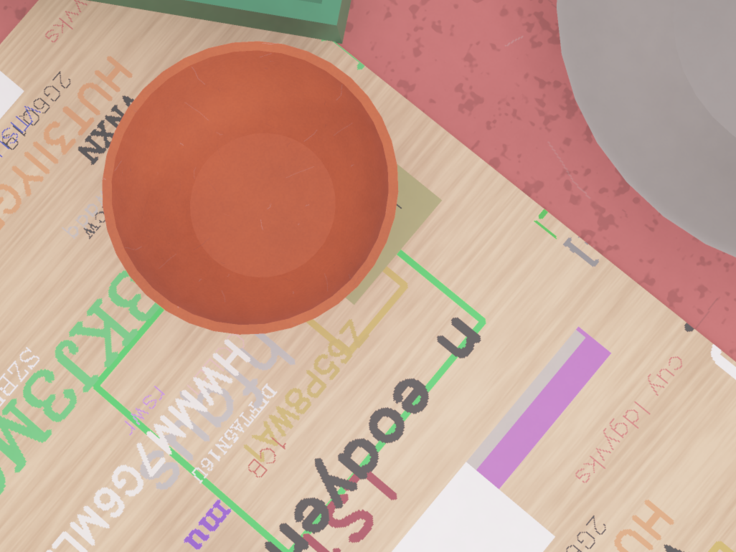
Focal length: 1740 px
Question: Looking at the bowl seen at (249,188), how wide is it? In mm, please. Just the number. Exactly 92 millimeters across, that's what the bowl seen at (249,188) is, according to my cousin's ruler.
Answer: 92

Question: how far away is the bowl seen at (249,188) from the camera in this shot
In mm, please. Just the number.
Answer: 574

